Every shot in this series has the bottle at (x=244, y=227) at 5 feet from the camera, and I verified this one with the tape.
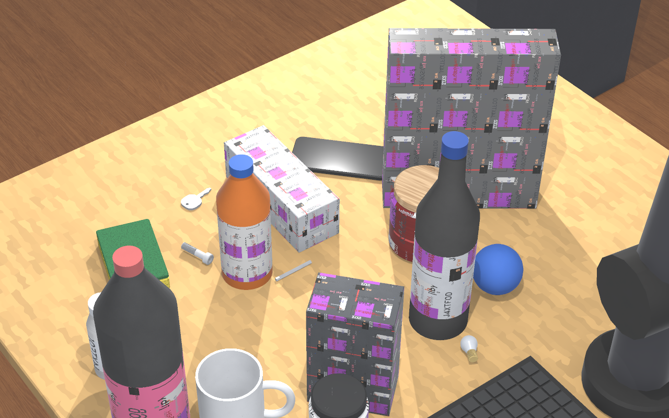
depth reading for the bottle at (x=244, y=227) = 5 feet
